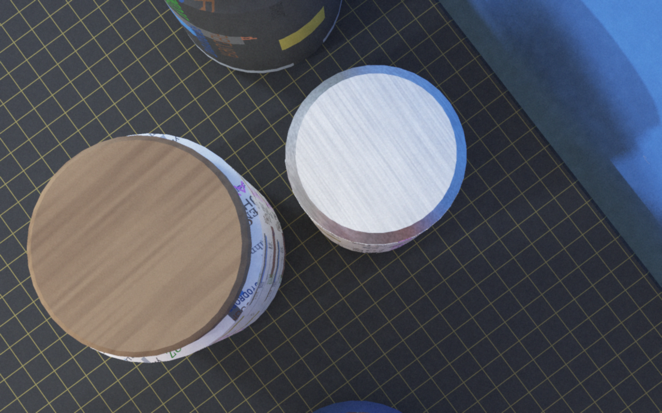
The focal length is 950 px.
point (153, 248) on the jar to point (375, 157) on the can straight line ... 3.3 inches
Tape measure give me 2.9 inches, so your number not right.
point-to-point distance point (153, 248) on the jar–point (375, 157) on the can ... 2.9 inches
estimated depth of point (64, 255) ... 11.2 inches
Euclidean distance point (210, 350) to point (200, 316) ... 4.7 inches
